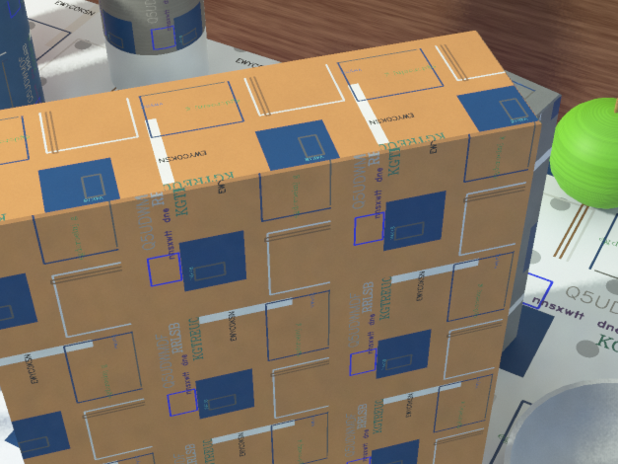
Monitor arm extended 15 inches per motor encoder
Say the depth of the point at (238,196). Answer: About 13.2 inches
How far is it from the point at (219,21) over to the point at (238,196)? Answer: About 34.4 inches
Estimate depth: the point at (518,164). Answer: About 14.1 inches
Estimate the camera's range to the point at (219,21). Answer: About 46.4 inches
